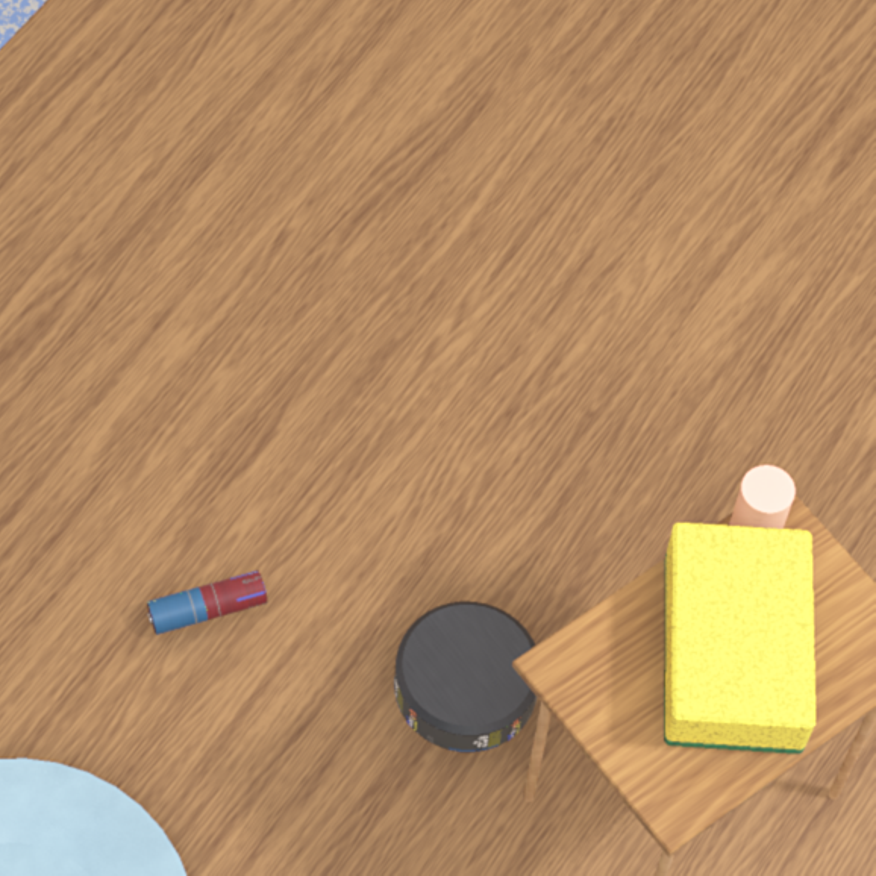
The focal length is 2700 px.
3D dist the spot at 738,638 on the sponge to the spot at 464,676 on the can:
0.25 m
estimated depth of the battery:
1.61 m
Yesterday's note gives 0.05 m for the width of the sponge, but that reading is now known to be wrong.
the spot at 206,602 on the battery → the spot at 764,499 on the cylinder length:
0.38 m
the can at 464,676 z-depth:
1.57 m
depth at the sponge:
1.35 m
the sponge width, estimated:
0.07 m
